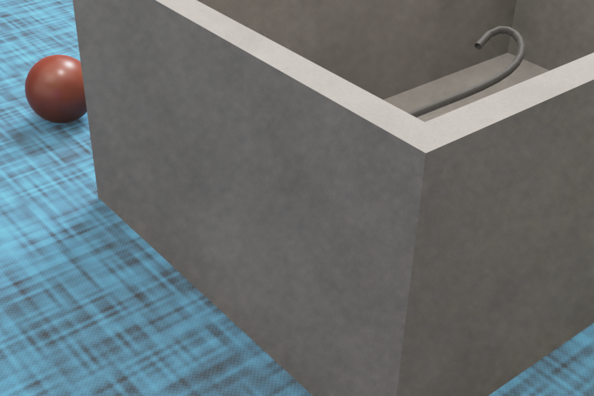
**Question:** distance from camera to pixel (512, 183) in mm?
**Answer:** 252 millimeters.

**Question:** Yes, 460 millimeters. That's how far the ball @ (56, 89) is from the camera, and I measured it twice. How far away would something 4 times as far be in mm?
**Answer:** 1840 millimeters.

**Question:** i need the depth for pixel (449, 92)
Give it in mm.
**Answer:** 521 millimeters.

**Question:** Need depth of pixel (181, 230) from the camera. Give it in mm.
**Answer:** 359 millimeters.

